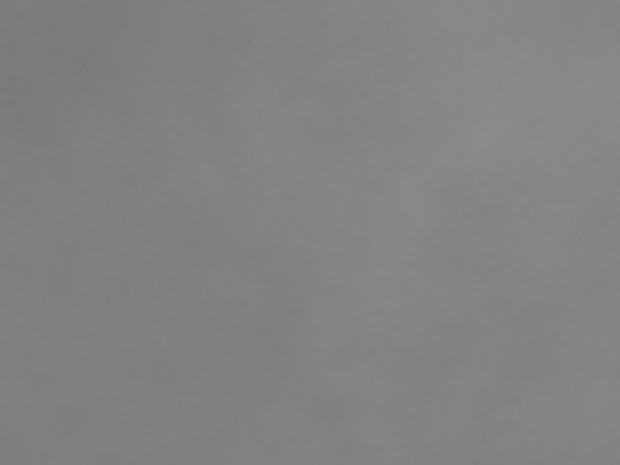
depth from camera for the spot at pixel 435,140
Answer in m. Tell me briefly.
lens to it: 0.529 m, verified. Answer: The spot at pixel 435,140 sits 0.529 m from the camera.
